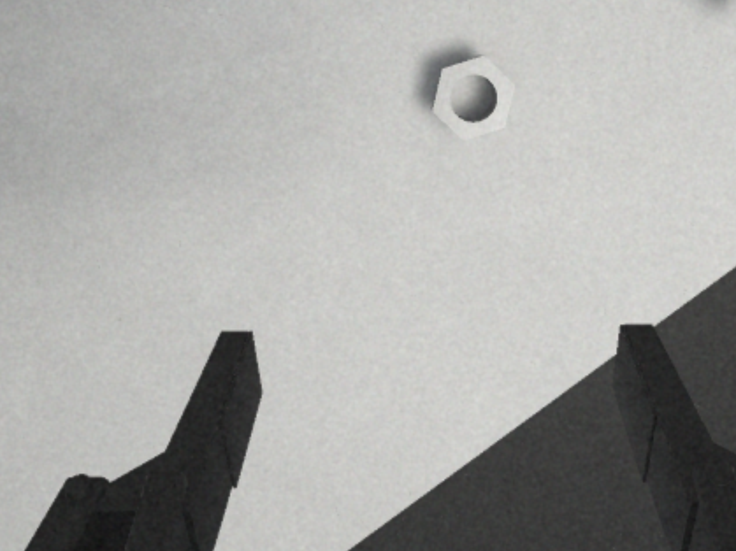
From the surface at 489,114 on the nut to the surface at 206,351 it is 0.21 m.
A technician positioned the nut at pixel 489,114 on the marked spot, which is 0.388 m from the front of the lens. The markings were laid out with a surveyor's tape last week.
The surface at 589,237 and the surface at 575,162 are 0.045 m apart.
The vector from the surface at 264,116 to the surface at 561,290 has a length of 0.193 m.
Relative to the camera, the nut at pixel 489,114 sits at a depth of 0.388 m.
